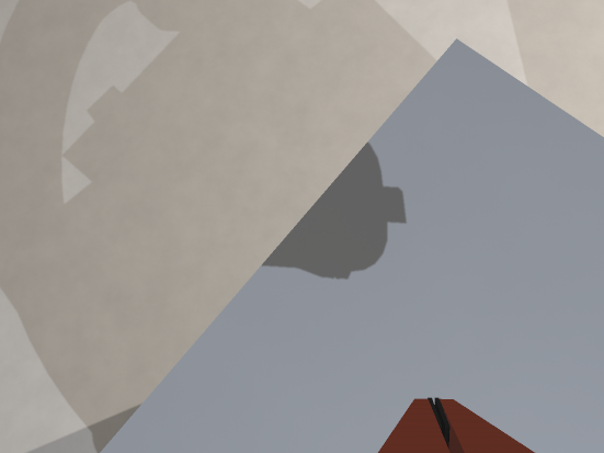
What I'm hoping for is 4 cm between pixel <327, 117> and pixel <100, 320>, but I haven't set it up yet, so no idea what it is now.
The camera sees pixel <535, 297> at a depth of 21 cm.
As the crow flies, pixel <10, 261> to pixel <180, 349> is 42 cm.
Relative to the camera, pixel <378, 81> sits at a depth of 122 cm.
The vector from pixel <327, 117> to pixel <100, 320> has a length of 63 cm.
